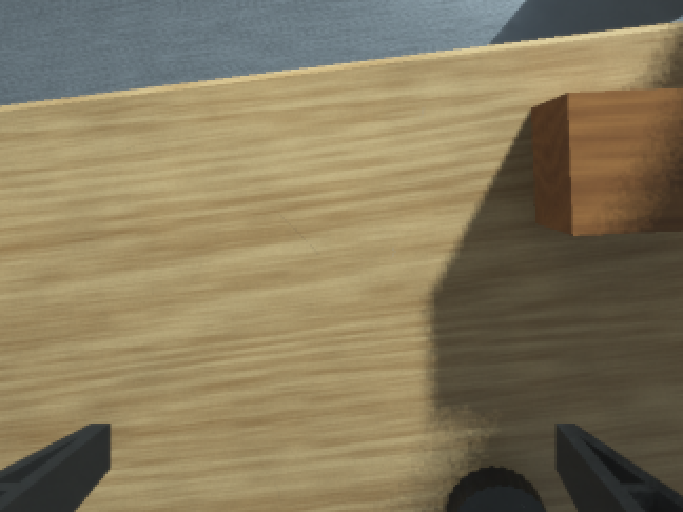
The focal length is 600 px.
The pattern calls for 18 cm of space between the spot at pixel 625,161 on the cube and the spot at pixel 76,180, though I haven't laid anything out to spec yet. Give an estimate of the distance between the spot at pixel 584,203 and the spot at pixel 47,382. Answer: 16.4 cm
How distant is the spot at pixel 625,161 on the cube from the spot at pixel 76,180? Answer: 15.5 cm
